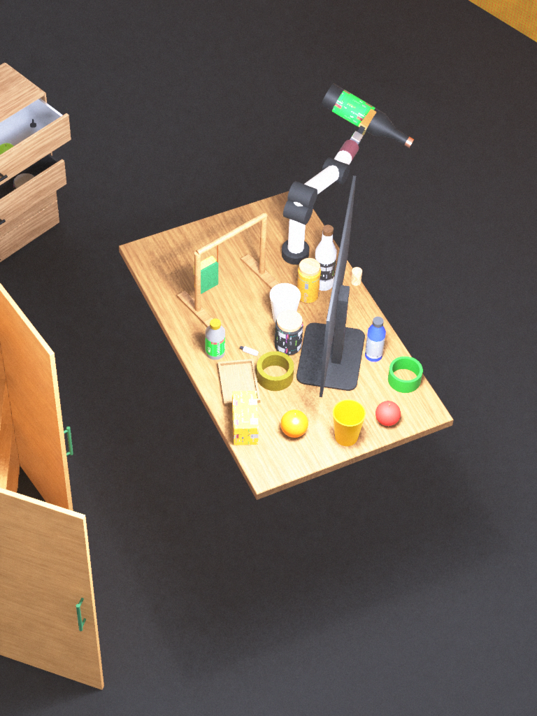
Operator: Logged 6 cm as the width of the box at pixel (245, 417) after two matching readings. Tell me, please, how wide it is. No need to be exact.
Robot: 6 cm.
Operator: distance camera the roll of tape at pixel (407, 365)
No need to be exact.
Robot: Approx. 413 cm.
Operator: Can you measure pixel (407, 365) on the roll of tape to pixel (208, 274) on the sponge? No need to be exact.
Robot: Approx. 56 cm.
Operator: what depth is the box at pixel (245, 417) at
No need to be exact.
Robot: Approx. 395 cm.
